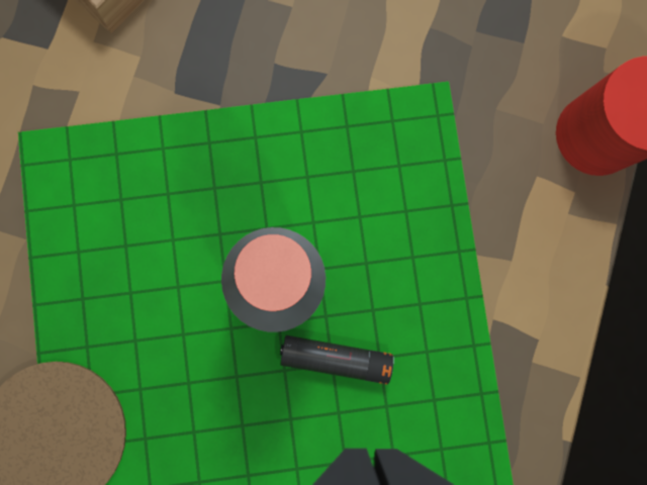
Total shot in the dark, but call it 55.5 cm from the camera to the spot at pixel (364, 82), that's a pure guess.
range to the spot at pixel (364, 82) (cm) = 43.1
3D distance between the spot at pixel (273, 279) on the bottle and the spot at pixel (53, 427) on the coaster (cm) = 21
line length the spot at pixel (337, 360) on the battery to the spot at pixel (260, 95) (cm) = 17.3
